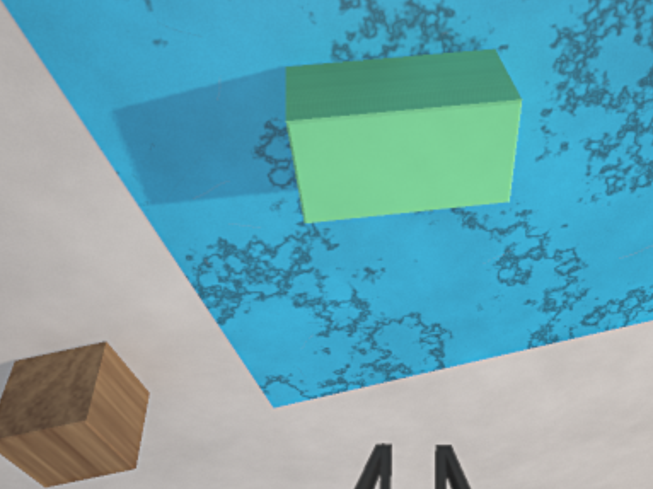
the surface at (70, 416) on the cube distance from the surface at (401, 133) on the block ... 0.206 m
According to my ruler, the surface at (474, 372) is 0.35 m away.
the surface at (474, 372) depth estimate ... 0.35 m
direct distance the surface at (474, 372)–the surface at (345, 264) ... 0.12 m
